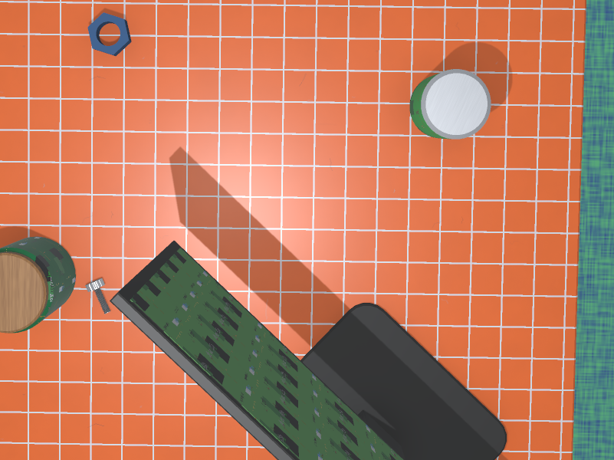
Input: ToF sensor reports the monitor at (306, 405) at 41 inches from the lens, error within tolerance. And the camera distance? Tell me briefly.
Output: That's given as 41 inches.
